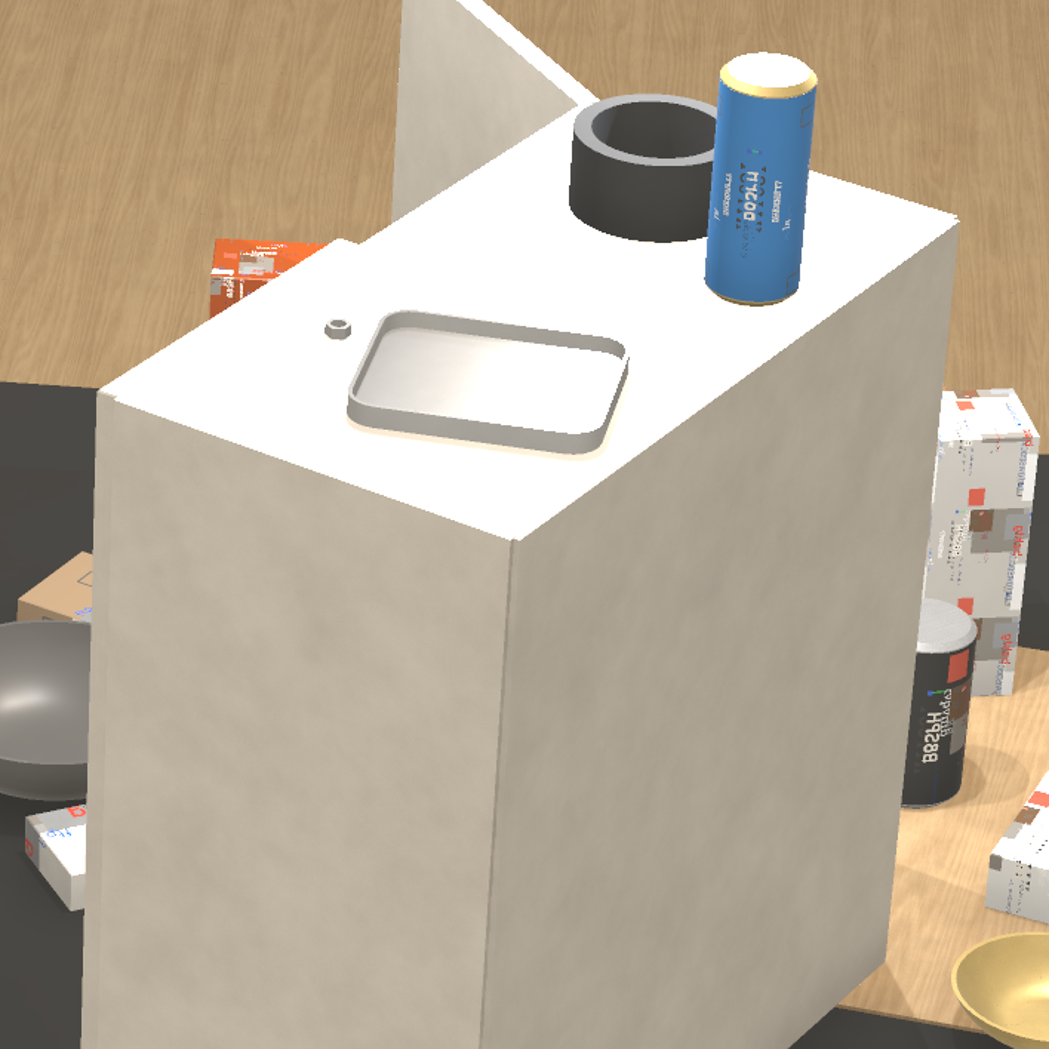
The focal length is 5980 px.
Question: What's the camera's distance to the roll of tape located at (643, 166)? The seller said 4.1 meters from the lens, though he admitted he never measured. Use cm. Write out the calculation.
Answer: Physical span ≈ 8.2 cm
Edge pixels: (570, 161), (712, 172)
Apparent span = √((712 − 570)² + (172 − 161)²) = 142 px
Depth = focal length × physical span ÷ apparent span = 5980 × 8.2 ÷ 142 = 345.3 cm
